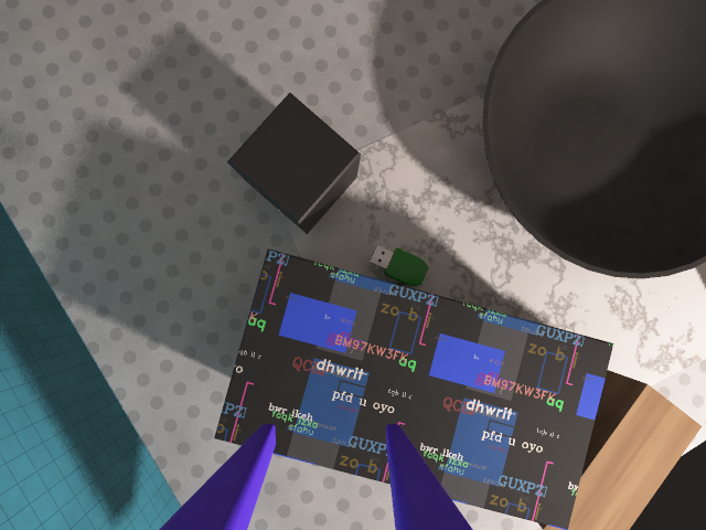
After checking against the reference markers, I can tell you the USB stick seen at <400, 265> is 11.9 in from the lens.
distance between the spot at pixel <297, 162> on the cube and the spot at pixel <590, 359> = 8.7 in
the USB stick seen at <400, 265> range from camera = 11.9 in
